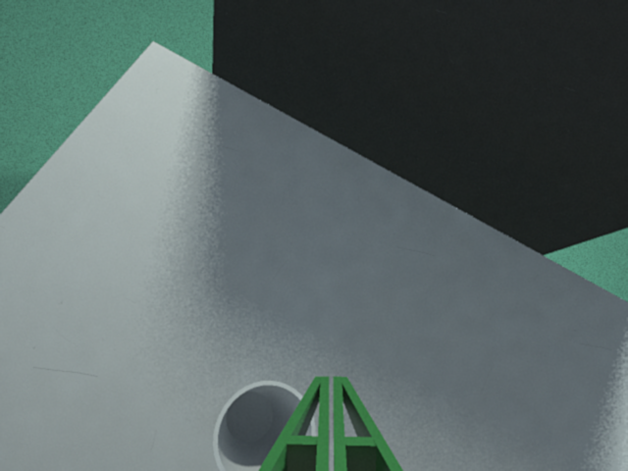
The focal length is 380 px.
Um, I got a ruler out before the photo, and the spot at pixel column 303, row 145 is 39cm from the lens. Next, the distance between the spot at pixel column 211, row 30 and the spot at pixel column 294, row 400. The 3D distance between the spot at pixel column 211, row 30 and the spot at pixel column 294, row 400 comes to 124.7cm.
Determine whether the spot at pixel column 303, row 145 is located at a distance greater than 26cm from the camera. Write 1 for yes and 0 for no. 1
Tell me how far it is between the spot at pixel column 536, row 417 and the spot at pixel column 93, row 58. Straight-line distance, the spot at pixel column 536, row 417 to the spot at pixel column 93, row 58: 126.6cm.
